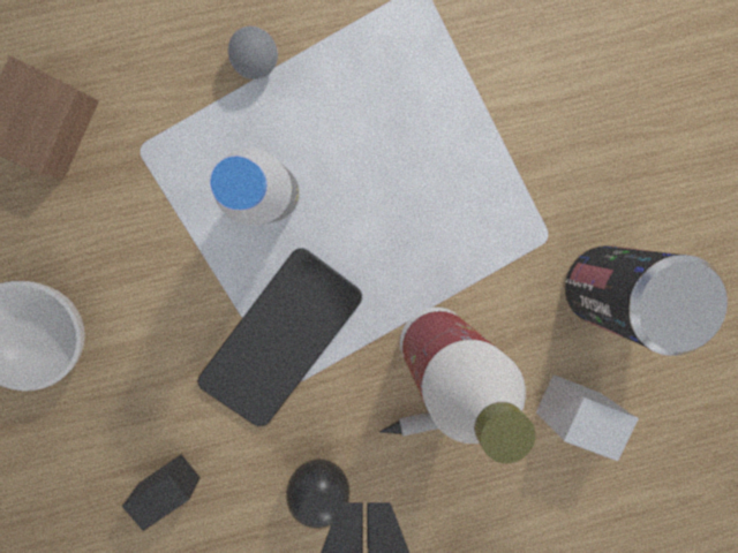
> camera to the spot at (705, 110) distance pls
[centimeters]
44.5cm
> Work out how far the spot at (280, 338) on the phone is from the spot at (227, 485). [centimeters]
15.3cm
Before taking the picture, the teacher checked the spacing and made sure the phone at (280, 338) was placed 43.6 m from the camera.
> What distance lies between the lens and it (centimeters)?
43.6 m can't be right. It looks like about 43.6cm.
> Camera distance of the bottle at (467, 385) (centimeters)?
29.5cm
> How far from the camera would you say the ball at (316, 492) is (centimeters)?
41.1cm
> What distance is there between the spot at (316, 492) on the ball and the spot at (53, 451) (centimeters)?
24.5cm
